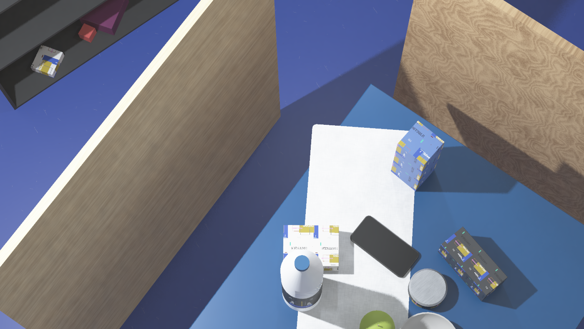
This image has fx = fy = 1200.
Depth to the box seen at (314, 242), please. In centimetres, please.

265

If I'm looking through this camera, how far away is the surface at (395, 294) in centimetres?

266

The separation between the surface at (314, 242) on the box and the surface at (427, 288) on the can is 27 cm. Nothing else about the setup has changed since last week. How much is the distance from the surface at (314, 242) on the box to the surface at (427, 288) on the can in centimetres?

27

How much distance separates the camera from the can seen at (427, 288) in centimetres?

265

